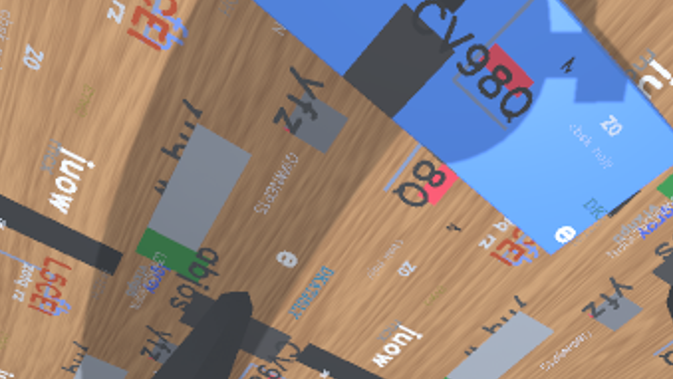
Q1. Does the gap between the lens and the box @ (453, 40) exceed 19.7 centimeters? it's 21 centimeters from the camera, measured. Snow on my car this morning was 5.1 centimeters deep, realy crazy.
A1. Yes

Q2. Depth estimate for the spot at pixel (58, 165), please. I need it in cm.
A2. 36.3 centimeters

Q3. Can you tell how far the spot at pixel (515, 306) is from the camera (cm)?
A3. 35.2 centimeters

